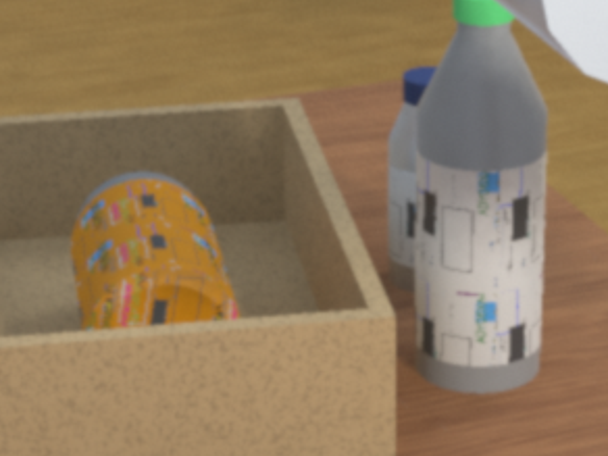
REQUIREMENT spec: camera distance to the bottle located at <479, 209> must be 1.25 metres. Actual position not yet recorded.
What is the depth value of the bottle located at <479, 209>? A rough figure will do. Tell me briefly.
Estimated at 1.1 metres.
